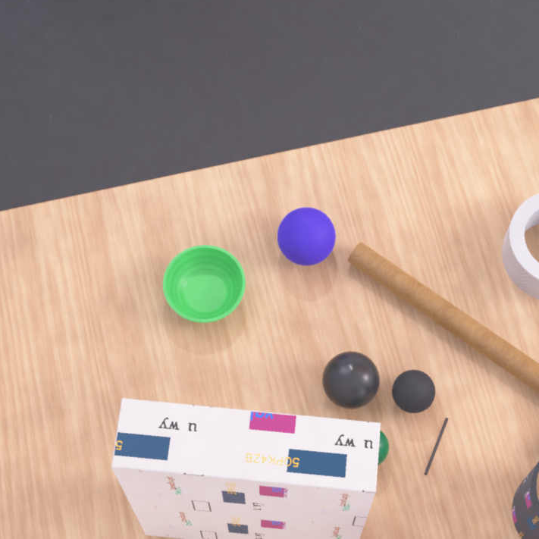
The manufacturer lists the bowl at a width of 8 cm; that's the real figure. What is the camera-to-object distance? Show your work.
True size ≈ 8.0 cm (from the question)
Edge pixels: (163, 283), (245, 283)
Size in pixels = 245 - 163 = 82 px
Focal length ≈ 1270 px
Distance from the camera = focal length × true size / size in pixels = 1270 × 8.0 / 82 = 123.9 cm
